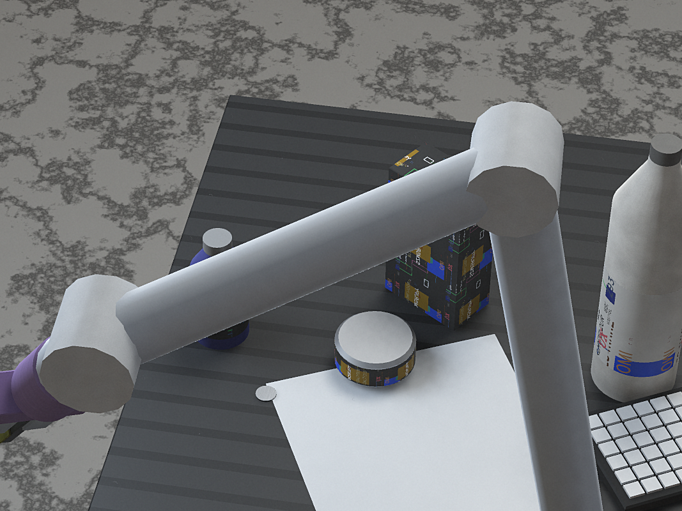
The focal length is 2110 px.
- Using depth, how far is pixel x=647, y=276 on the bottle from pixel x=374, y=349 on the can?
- Around 0.3 metres, point to point.
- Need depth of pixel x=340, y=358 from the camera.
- It's about 2.17 metres away.
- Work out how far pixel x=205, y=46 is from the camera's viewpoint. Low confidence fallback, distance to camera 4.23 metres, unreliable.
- I'd say 4.1 metres.
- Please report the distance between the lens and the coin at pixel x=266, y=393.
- The coin at pixel x=266, y=393 sits about 2.17 metres away.
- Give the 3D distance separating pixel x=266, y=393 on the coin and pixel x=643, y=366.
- 0.39 metres
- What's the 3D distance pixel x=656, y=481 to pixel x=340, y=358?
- That's roughly 0.35 metres.
